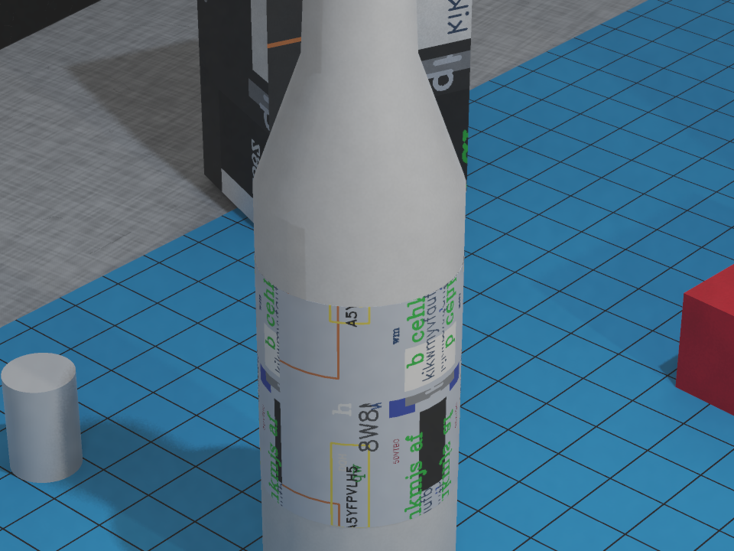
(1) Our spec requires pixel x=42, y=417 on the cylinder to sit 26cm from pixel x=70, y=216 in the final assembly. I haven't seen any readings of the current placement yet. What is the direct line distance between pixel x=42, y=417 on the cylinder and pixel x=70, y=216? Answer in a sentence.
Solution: I get 19cm.
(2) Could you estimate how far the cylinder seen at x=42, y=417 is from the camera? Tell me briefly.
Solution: Roughly 70cm.
